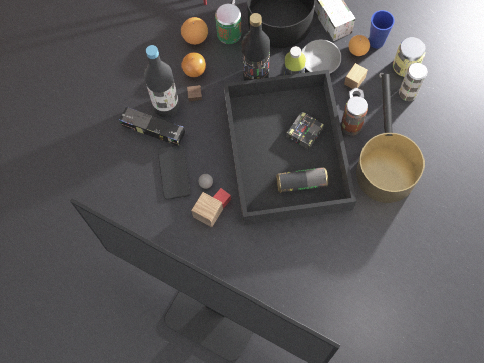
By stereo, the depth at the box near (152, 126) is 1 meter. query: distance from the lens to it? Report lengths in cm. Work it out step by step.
Depth ≈ 100.0 cm (given)
No estimate is needed, so the answer is 100.0 cm.
